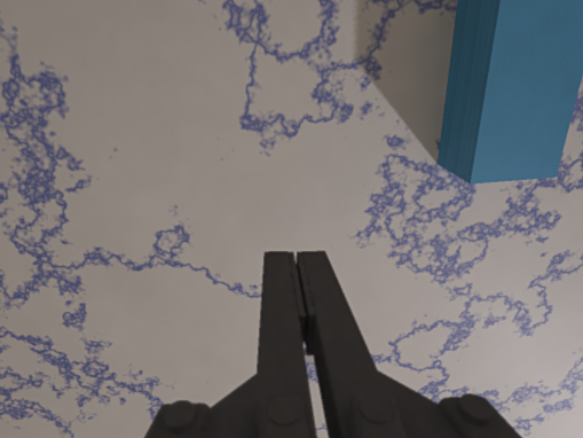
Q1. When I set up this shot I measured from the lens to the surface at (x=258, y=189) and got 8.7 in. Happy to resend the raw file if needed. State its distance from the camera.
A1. 8.7 in

